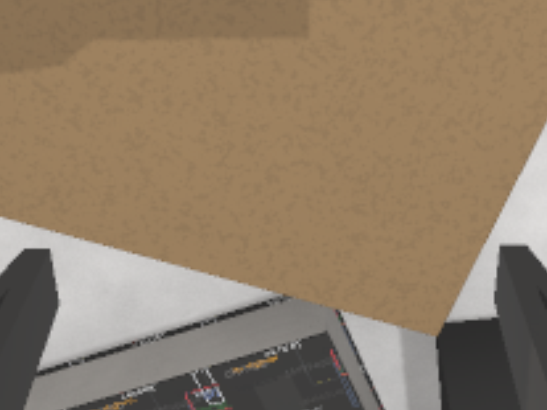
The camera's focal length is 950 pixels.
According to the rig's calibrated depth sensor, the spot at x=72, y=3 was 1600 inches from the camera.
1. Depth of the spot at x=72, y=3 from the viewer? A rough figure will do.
I think there's been a mix-up: it looks like 10 inches, not 1600 inches.
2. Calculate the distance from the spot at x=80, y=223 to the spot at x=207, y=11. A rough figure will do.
3 inches
